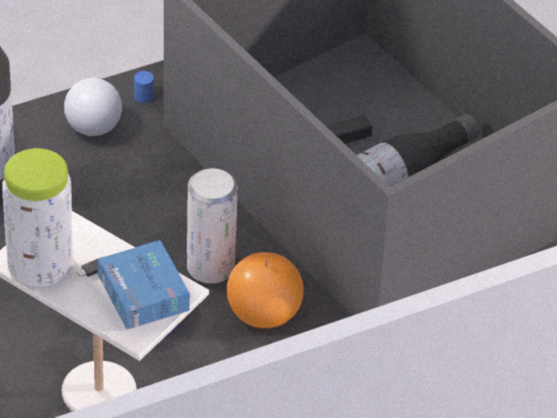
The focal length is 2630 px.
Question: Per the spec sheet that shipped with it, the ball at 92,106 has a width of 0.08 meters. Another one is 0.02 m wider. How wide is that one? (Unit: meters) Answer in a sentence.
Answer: It works out to 0.1 m.

